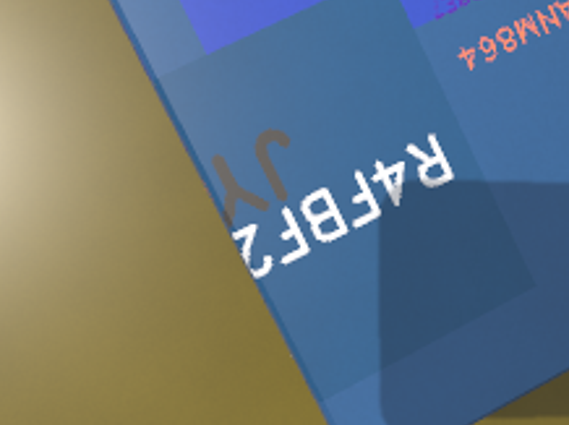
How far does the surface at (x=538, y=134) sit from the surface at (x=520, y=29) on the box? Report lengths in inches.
0.7 inches.

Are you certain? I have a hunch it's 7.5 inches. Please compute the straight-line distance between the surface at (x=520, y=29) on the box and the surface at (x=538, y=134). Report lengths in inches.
0.7 inches.

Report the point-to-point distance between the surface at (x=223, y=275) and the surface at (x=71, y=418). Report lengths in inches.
1.6 inches.

